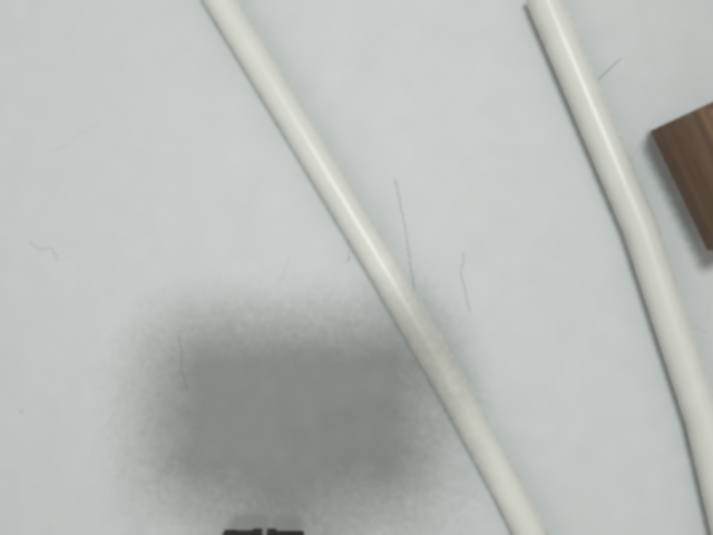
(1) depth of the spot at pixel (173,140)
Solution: 168 mm.
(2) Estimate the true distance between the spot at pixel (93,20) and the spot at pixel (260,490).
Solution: 117 mm.
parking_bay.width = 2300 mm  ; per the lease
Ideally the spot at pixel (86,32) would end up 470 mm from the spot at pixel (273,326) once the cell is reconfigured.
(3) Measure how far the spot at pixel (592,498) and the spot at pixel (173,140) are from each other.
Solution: 124 mm.
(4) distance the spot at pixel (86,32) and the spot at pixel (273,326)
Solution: 82 mm.
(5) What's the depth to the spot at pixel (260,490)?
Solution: 169 mm.
